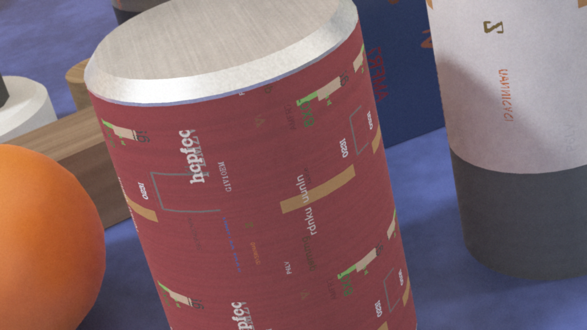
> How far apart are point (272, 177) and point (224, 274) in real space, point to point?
3.2 centimeters
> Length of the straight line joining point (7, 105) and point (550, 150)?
26.7 centimeters
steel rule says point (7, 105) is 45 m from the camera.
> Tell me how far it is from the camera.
About 44.6 centimeters, going by the photo. Is 45 m a typo?
